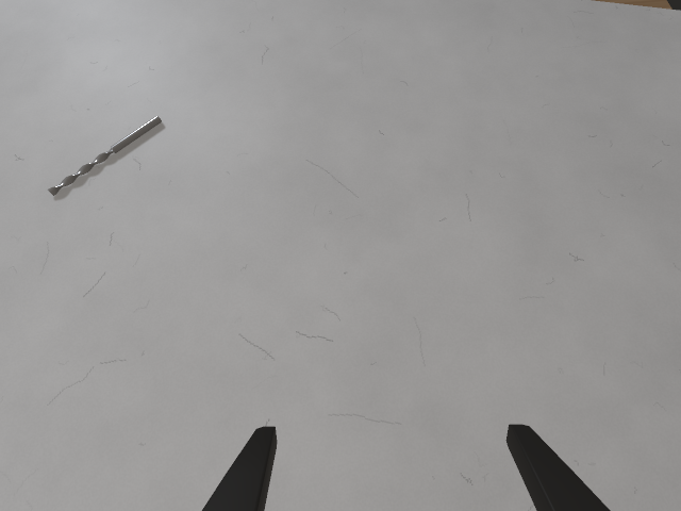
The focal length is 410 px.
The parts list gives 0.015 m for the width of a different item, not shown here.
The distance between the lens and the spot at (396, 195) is 0.192 m.
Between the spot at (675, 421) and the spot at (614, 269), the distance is 0.06 m.
